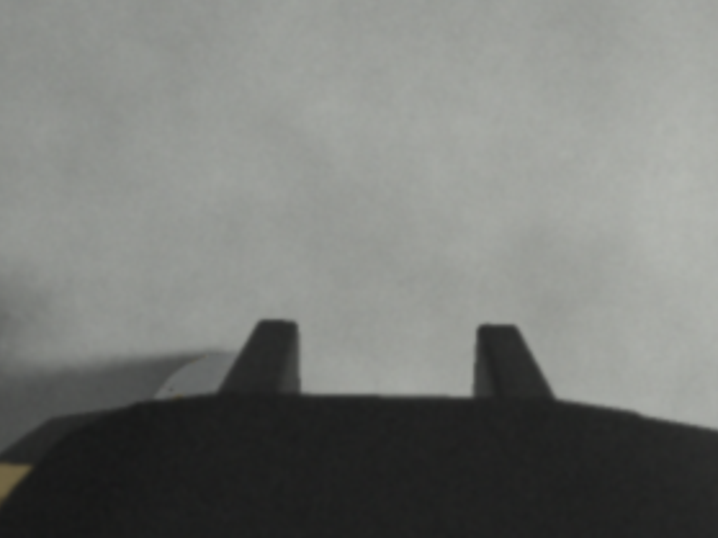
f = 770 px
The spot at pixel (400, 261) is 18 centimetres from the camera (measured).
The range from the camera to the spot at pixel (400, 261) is 18 centimetres.
